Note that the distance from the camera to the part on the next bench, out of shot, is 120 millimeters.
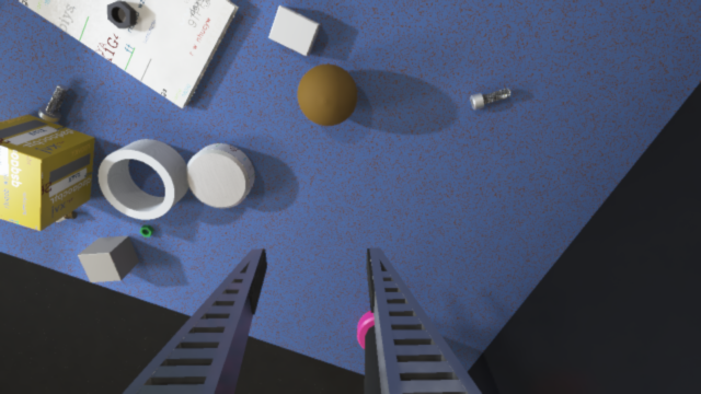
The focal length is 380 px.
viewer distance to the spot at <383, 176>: 524 millimeters.
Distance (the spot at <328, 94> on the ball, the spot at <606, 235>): 409 millimeters.
